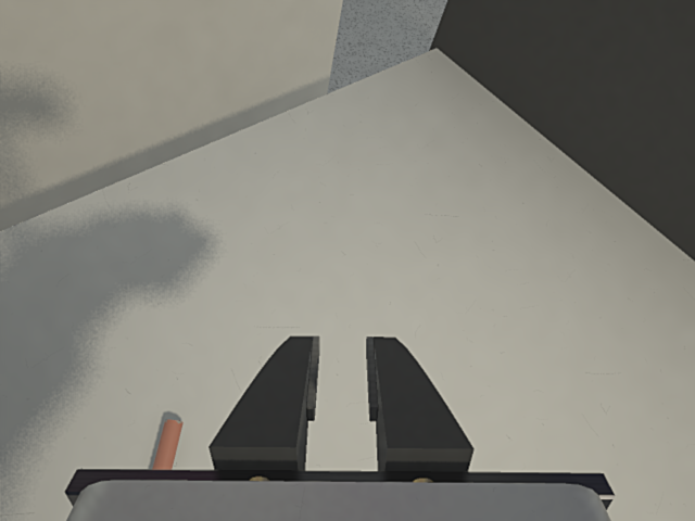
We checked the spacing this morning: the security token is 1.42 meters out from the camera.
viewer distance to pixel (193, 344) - 0.4 meters
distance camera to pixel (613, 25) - 0.51 meters
